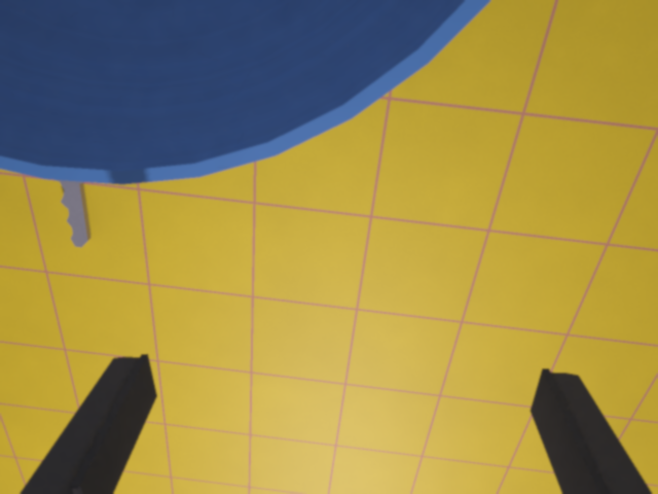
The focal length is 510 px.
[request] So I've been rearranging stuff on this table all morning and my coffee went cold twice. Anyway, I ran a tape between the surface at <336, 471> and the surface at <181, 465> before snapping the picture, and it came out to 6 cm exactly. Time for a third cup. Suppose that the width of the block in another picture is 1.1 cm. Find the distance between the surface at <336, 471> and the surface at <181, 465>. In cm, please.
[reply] 6 cm
